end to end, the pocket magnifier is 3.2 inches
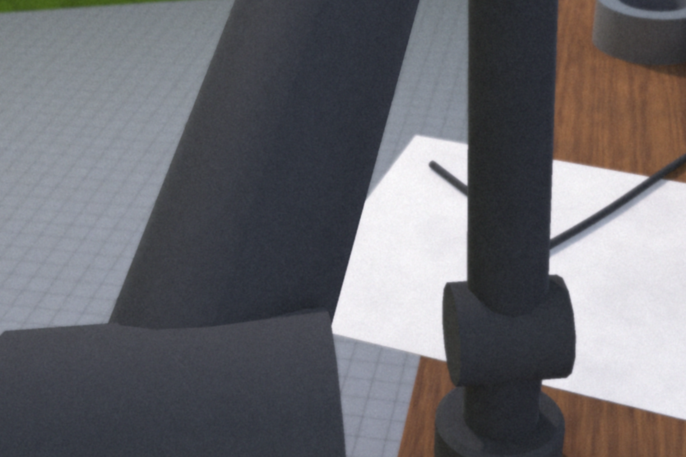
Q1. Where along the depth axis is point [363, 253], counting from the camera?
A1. About 34 inches

